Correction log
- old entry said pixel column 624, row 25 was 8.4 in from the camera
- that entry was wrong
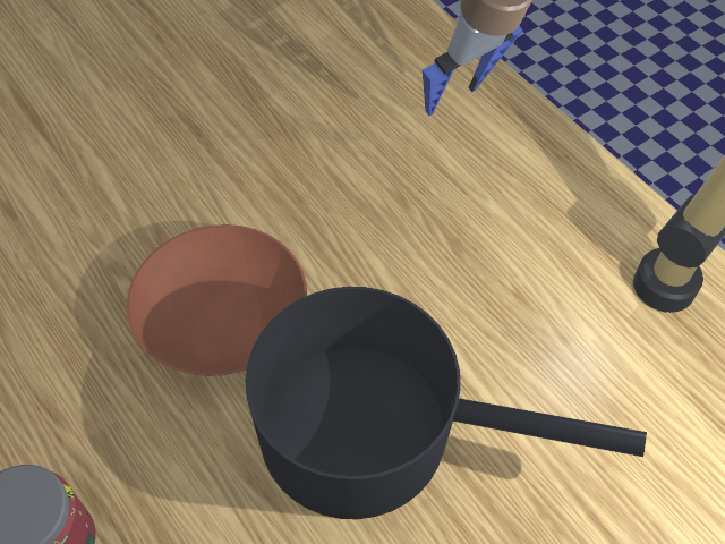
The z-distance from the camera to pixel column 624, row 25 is 91 in.
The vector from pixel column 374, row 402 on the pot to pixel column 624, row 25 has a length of 68.9 in.
